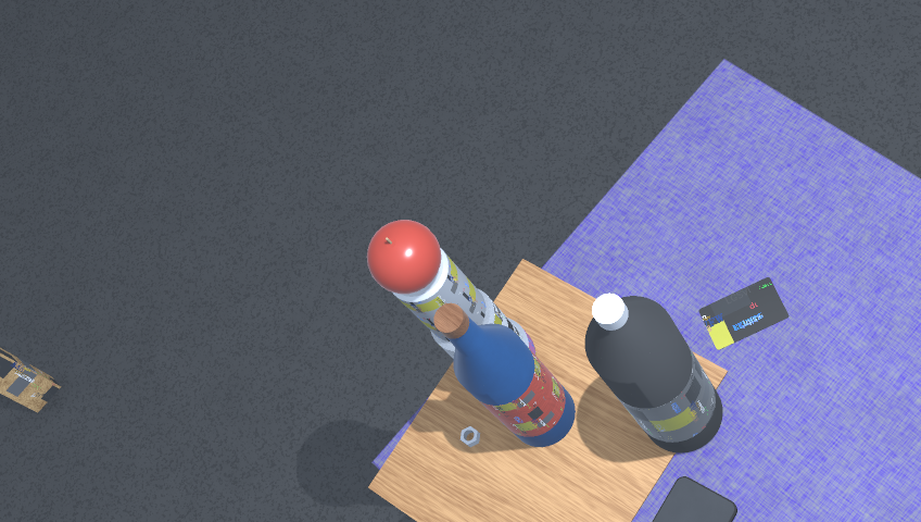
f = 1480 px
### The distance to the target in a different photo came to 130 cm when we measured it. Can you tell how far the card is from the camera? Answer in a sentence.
The distance between the lens and the card is 162 cm.

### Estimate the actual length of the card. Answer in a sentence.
Along its longest axis, the card measures 9 cm.

